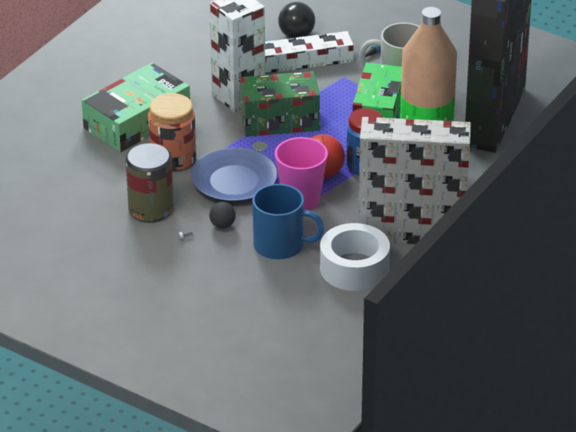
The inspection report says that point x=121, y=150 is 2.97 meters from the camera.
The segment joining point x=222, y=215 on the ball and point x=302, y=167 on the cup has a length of 0.13 meters.
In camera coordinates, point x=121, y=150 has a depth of 2.97 meters.
